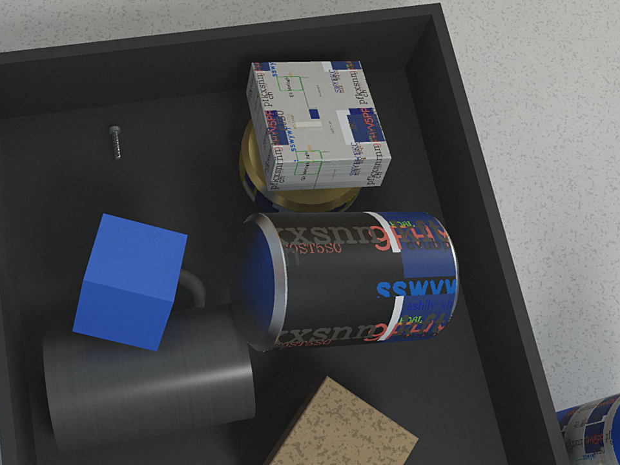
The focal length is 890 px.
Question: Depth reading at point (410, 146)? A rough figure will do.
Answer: 62 cm.

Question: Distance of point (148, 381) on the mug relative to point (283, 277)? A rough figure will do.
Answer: 10 cm.

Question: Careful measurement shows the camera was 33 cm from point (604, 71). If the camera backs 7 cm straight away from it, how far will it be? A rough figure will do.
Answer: 40 cm.

